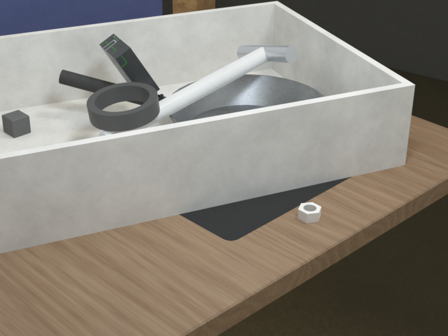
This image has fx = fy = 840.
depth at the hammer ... 1231 mm
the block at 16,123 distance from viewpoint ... 1211 mm
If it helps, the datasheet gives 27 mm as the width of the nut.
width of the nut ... 27 mm
